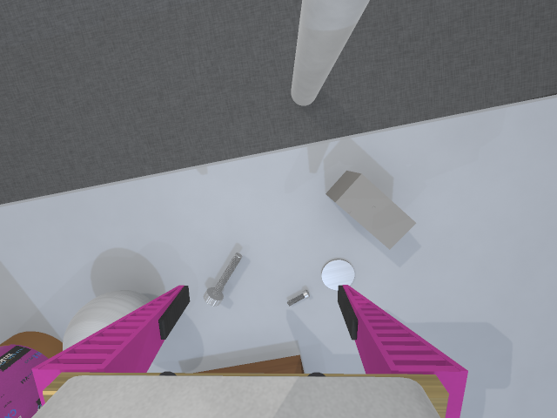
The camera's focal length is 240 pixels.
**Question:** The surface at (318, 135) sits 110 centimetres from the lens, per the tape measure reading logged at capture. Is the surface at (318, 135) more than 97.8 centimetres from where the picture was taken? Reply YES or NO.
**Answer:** YES

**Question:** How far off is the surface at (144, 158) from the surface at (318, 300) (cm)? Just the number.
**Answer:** 115.6

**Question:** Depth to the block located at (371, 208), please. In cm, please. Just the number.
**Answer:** 18.2

